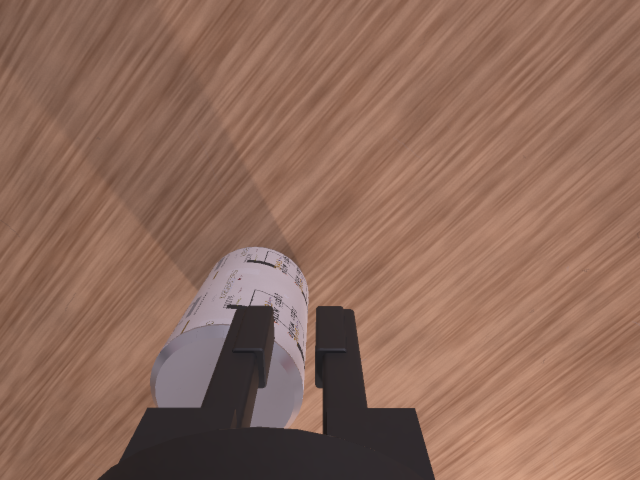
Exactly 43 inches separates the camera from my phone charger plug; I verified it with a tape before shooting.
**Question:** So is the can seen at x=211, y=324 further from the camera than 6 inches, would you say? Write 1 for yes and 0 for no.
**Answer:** 1

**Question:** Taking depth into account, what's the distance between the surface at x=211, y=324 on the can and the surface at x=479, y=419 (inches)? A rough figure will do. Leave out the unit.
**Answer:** 10

